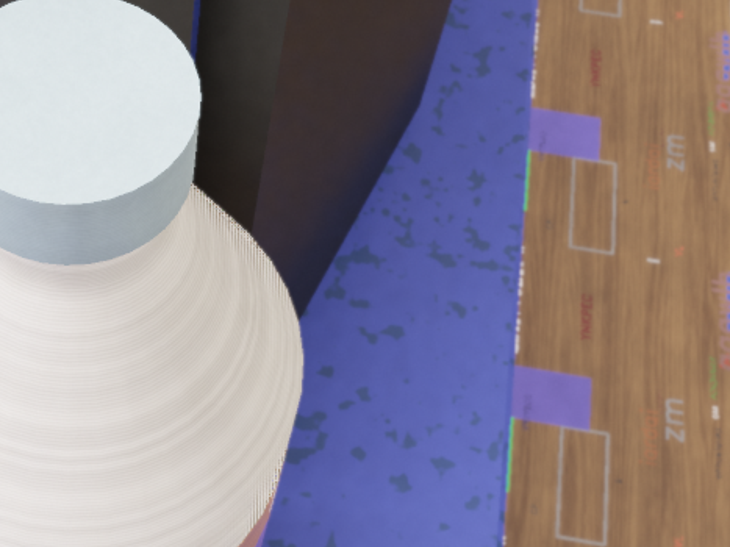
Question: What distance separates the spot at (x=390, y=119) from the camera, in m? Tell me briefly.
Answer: Relative to the camera, the spot at (x=390, y=119) sits at a depth of 0.385 m.

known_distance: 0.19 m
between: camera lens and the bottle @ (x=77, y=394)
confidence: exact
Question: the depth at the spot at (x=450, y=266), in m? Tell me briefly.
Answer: Relative to the camera, the spot at (x=450, y=266) sits at a depth of 0.418 m.

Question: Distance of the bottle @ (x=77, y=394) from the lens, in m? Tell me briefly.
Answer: The camera sees the bottle @ (x=77, y=394) at a depth of 0.19 m.

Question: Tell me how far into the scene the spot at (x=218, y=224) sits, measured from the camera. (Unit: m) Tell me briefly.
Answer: The spot at (x=218, y=224) is at a depth of 0.207 m.

